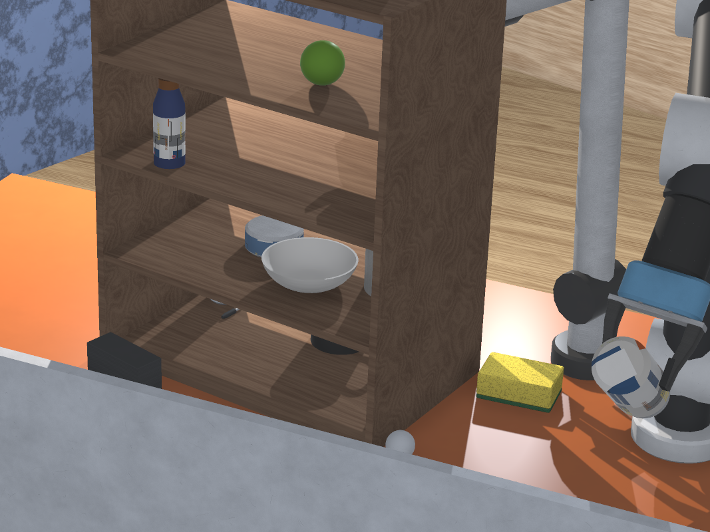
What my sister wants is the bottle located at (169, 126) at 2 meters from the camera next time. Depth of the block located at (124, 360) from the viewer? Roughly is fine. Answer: 2.7 meters.
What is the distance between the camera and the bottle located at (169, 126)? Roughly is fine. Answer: Somewhere near 2.6 meters.
